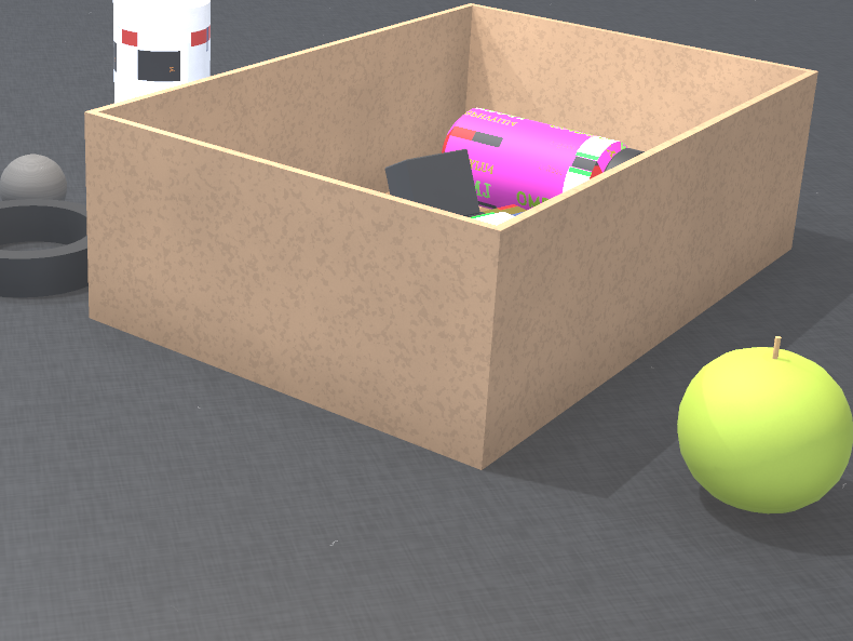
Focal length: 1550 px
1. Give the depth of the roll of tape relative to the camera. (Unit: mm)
880 mm
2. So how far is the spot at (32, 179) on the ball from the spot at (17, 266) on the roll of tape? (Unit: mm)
112 mm
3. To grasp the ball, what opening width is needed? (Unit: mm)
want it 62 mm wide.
40 mm
